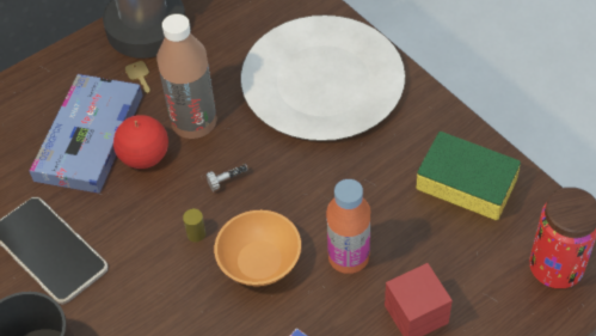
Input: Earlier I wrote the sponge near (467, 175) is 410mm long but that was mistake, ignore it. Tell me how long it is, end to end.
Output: 111mm
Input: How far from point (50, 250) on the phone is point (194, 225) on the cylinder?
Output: 169mm
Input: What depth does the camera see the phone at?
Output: 1205mm
